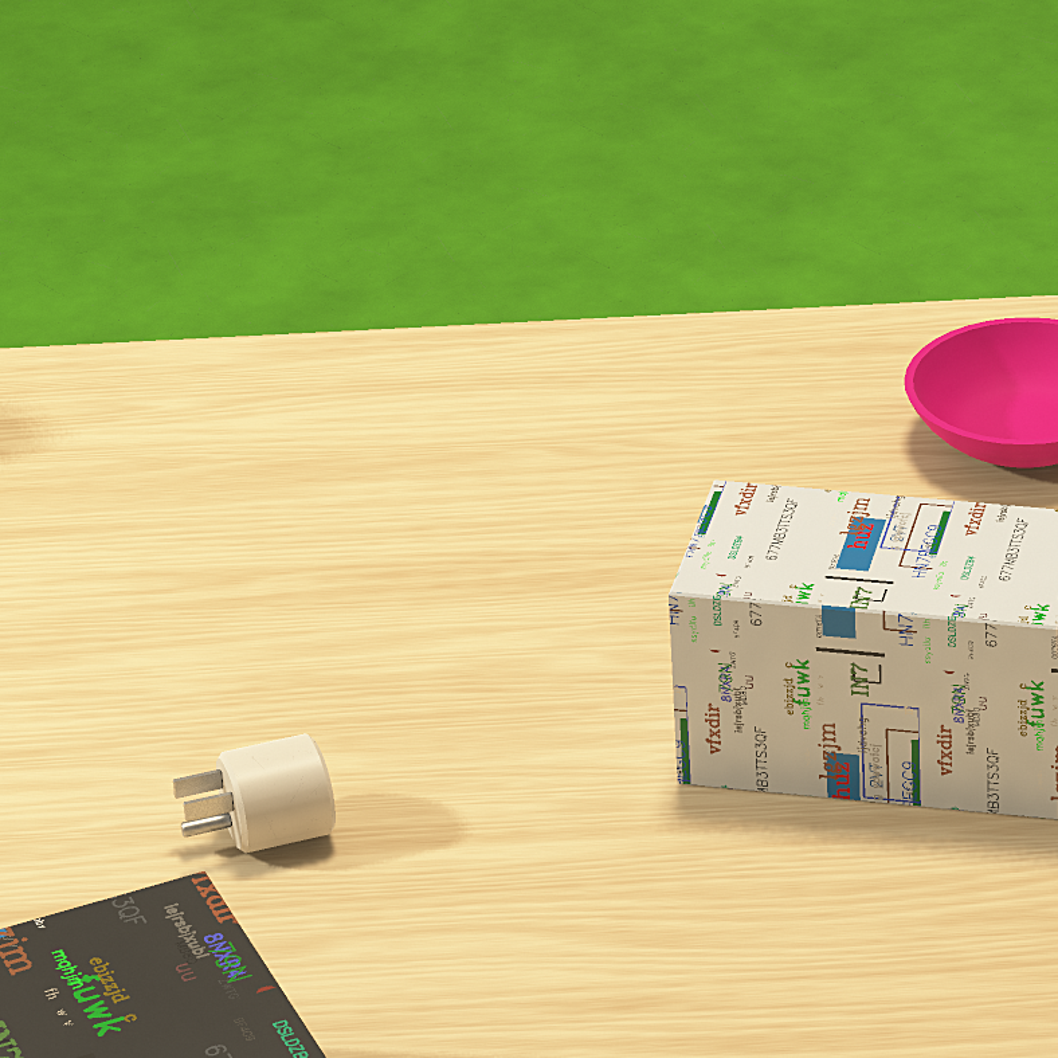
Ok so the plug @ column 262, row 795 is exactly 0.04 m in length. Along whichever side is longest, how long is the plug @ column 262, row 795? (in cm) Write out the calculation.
Actual size ≈ 4.0 cm (given)
Answer: 4.0 cm
